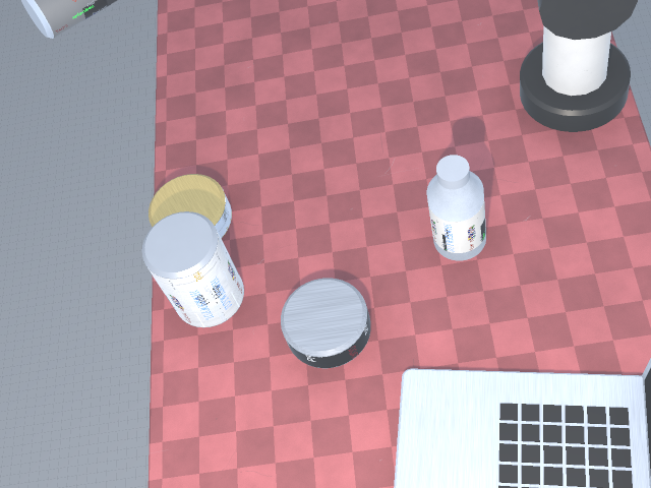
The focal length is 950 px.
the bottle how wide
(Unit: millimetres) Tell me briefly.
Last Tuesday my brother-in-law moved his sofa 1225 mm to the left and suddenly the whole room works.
The span of the bottle from edge to edge is 53 mm.

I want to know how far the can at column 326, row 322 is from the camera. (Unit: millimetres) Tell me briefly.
The range from the camera to the can at column 326, row 322 is 909 mm.

